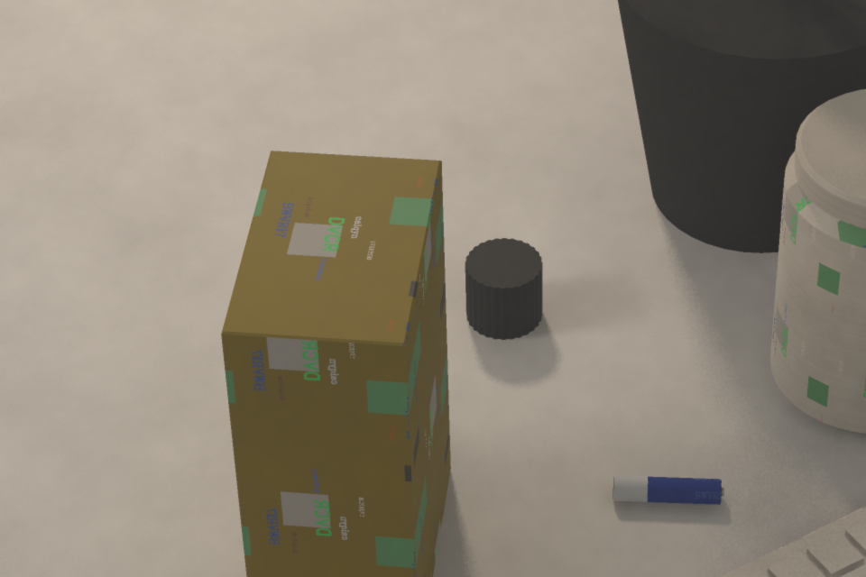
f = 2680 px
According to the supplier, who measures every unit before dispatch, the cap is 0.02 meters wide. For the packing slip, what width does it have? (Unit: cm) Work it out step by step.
Real size = 2.0 cm, as given
Answer: 2.0 cm
